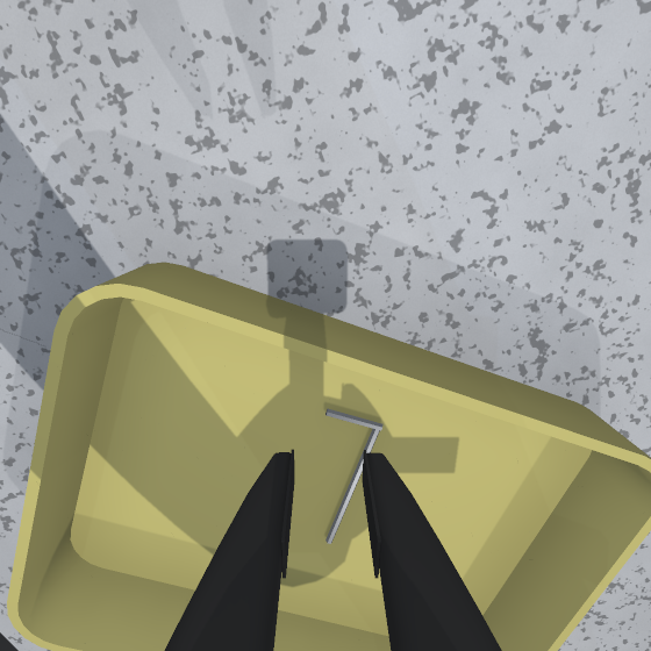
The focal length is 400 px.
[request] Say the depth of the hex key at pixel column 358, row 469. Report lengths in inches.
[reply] 8.6 in
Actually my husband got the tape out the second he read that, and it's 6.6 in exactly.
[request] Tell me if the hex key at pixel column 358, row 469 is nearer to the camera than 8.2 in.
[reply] yes
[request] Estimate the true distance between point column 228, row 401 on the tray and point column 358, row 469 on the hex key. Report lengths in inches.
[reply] 2.4 in
